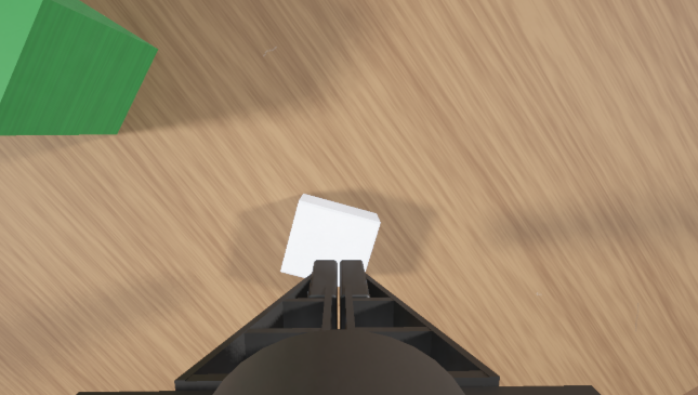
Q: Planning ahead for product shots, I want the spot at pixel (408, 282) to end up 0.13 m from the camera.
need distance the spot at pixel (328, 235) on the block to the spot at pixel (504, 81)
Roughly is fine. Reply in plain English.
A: The spot at pixel (328, 235) on the block and the spot at pixel (504, 81) are 0.13 m apart.
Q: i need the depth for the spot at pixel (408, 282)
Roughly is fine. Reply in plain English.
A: The camera depth at the spot at pixel (408, 282) is 0.23 m.
